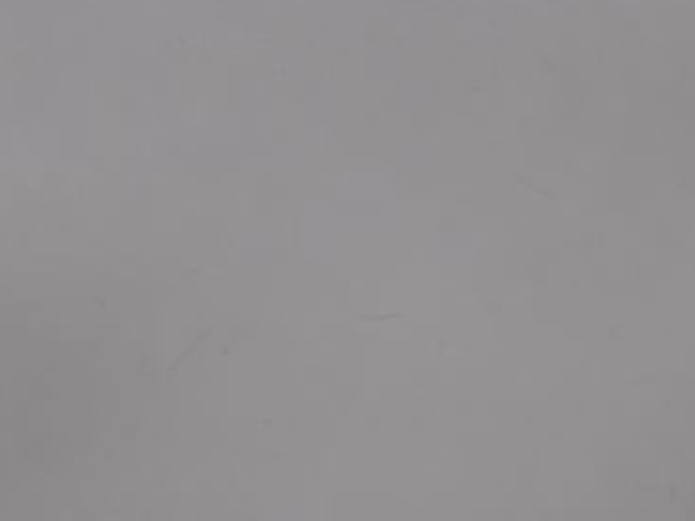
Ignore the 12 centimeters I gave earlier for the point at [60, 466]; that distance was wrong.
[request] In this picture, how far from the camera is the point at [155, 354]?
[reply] 25.6 centimeters
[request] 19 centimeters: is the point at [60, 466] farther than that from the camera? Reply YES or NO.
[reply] YES
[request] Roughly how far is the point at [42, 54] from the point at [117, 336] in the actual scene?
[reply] 8 centimeters
